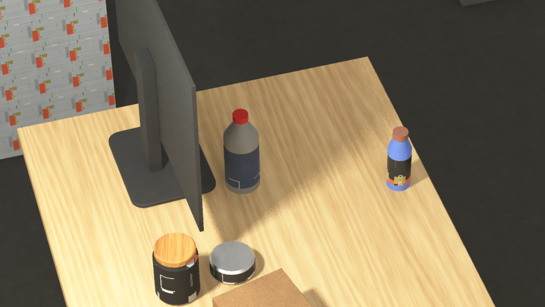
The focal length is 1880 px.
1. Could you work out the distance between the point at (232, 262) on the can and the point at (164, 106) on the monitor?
approximately 0.32 m
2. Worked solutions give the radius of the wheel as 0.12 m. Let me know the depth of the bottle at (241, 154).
approximately 3.57 m
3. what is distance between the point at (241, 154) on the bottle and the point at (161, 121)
approximately 0.17 m
